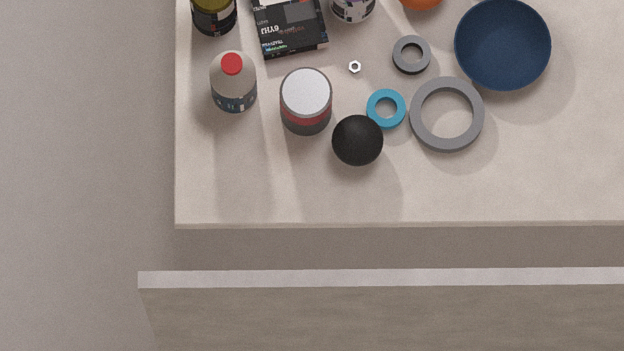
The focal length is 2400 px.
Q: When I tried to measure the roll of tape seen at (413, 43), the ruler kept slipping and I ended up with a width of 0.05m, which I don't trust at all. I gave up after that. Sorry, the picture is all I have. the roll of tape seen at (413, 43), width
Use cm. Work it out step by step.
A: Depth ≈ 344.5 cm
Edges: (392, 55), (431, 55)
Size in the image = 431 - 392 = 39 px
Actual size = depth · size in the image / focal length = 344.5 · 39 / 2400 = 5.6 cm
